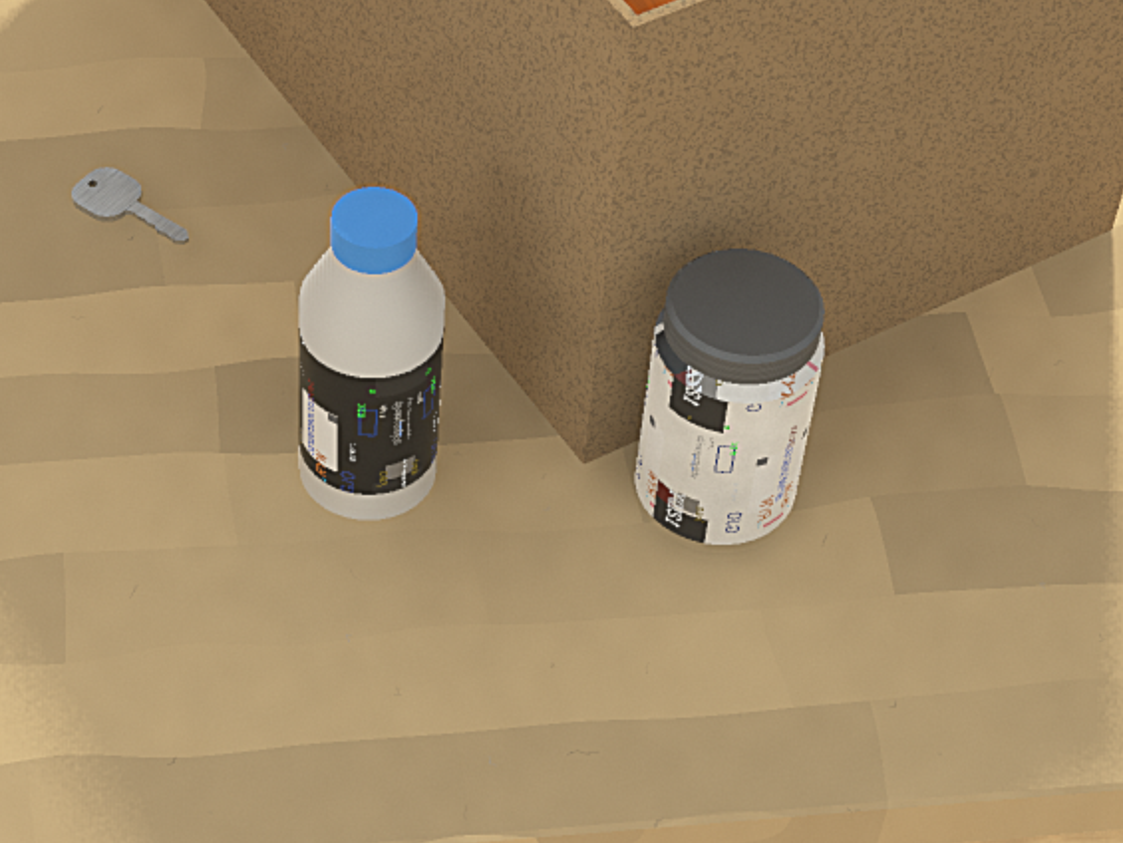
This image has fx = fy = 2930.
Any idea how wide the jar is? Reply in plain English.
Around 60mm across.
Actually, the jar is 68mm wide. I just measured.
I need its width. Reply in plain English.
68mm
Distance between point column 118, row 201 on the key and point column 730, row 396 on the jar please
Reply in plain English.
It comes to 345mm.
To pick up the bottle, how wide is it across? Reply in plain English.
58mm
